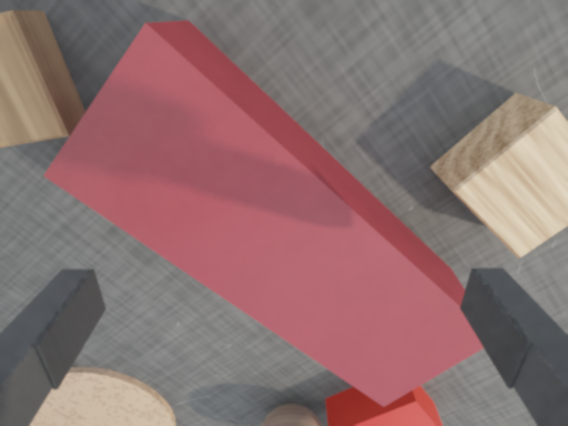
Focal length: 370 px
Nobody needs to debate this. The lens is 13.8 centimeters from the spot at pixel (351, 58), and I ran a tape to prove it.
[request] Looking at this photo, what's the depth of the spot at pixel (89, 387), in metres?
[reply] That's 0.223 metres.
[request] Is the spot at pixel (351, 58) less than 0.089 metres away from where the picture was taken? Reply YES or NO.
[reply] NO.
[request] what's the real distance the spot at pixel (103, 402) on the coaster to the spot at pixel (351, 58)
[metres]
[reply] Straight line: 0.24 metres.
